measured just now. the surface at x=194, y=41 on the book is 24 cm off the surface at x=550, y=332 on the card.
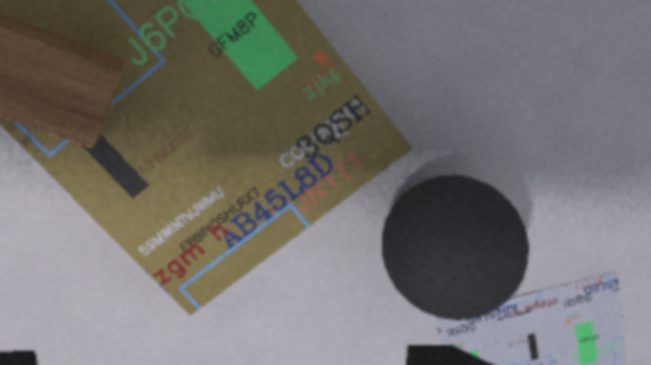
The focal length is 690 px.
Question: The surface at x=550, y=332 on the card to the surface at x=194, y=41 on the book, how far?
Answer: 24 cm

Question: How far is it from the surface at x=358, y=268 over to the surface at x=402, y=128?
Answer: 7.5 cm

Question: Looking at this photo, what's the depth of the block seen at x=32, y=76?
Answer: 25.7 cm

